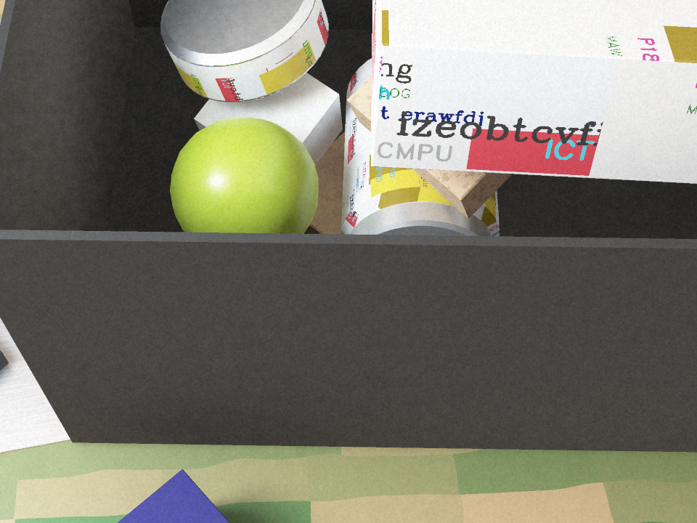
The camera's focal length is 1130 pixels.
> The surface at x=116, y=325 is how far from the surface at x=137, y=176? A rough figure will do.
23 centimetres
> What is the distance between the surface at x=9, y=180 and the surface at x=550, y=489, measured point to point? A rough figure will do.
33 centimetres
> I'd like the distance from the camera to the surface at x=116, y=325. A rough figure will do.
50 centimetres
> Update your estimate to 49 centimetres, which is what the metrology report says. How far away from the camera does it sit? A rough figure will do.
49 centimetres
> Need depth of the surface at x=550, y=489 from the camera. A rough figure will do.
61 centimetres
